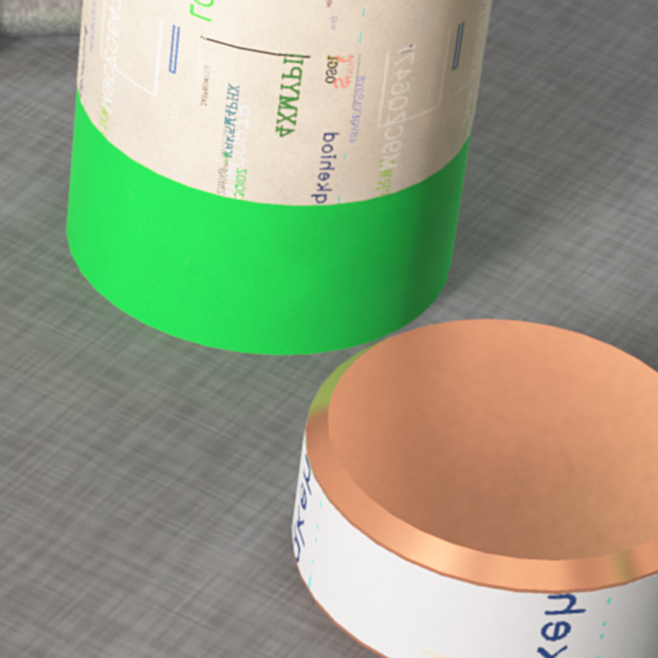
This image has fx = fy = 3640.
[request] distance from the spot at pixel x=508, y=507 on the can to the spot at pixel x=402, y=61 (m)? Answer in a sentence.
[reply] The segment joining the spot at pixel x=508, y=507 on the can and the spot at pixel x=402, y=61 has a length of 0.106 m.
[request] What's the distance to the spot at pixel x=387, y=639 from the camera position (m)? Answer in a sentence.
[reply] Measured from the camera, the spot at pixel x=387, y=639 is 0.711 m away.
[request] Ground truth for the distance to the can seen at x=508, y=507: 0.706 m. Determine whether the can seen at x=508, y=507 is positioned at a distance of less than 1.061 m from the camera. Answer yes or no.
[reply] Yes.
